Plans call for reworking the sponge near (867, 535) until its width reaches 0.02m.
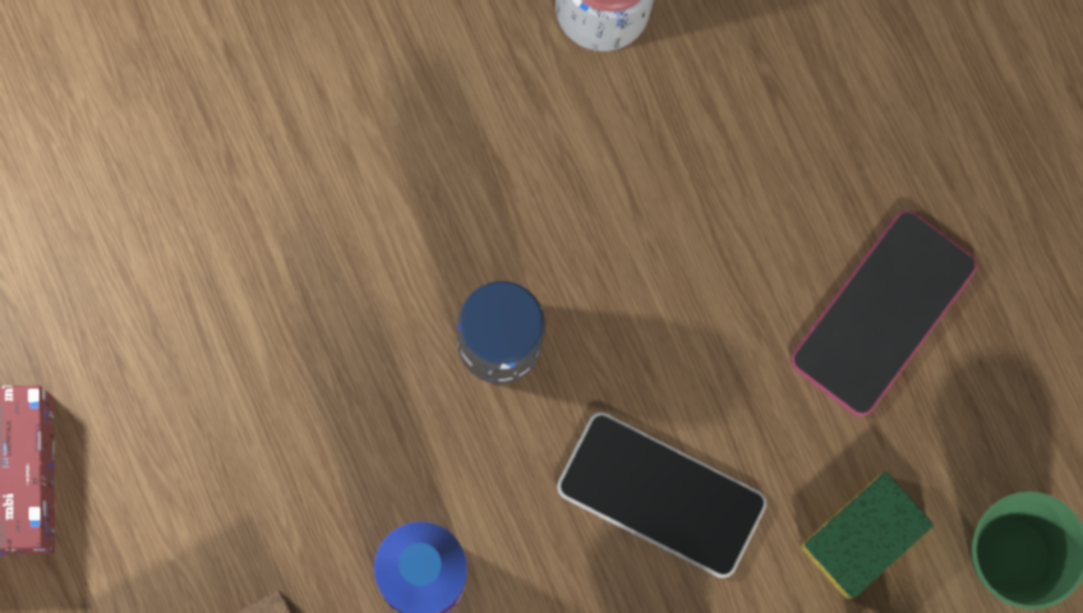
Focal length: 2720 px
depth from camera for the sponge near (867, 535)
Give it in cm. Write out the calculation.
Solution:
Real size ≈ 5.5 cm
Opposite edges: (843, 509), (891, 563)
Size in pixels = √((891 − 843)² + (563 − 509)²) = 72 px
Distance from the camera = focal length × real size ÷ size in pixels = 2720 × 5.5 ÷ 72 = 207.8 cm
